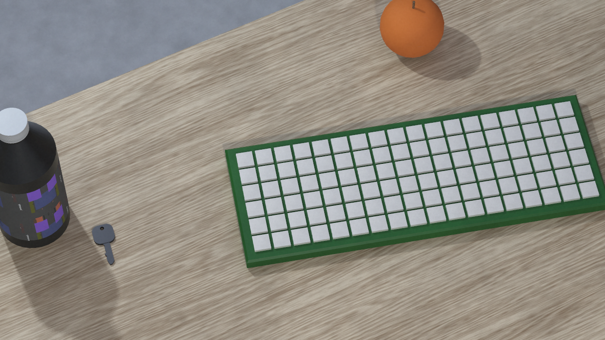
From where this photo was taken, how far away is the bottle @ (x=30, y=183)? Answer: About 1.7 m
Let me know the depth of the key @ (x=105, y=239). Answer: About 1.8 m
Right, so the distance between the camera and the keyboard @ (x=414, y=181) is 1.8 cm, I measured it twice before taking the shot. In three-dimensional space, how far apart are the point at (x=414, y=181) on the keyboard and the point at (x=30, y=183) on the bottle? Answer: About 0.38 m
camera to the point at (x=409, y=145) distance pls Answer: About 1.84 m
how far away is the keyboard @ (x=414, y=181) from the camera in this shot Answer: Roughly 1.81 m. The 1.8 cm figure must have the wrong number or unit.
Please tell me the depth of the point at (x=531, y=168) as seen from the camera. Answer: About 1.82 m
